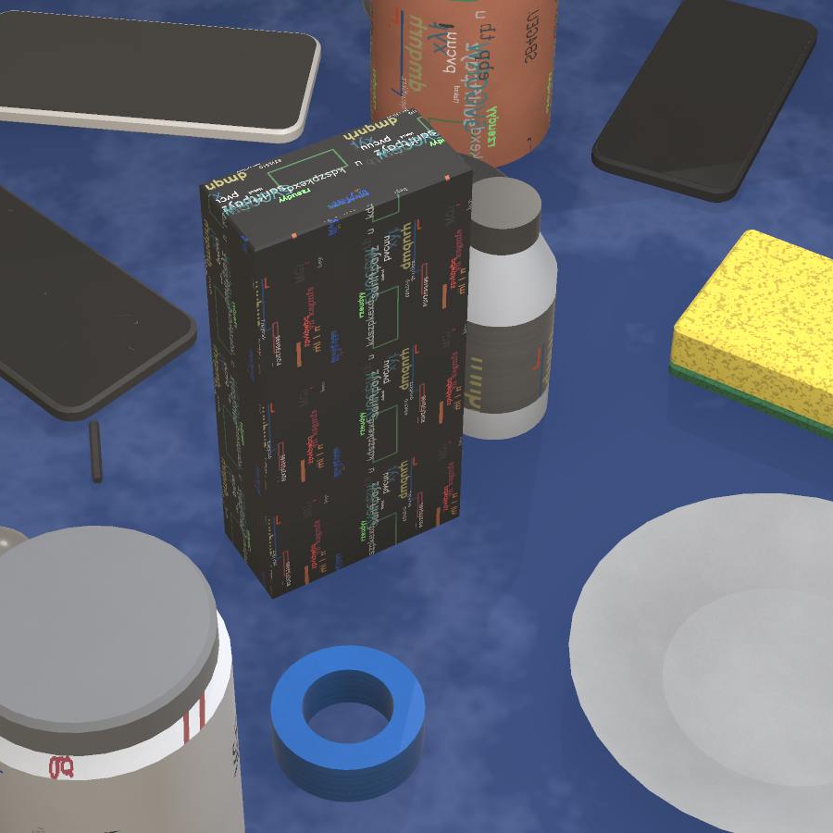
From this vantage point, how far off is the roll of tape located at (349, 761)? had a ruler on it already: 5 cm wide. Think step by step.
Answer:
Actual size ≈ 5.0 cm (given)
Edge pixels: (271, 723), (424, 723)
Size in the image = 424 − 271 = 153 px
Focal length ≈ 2240 px
Depth = focal length × actual size ÷ size in the image = 2240 × 5.0 ÷ 153 = 73.2 cm
